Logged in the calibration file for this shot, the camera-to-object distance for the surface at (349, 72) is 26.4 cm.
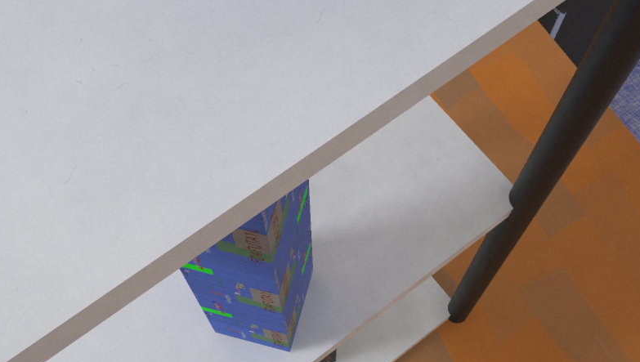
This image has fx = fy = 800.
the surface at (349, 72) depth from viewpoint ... 26.4 cm
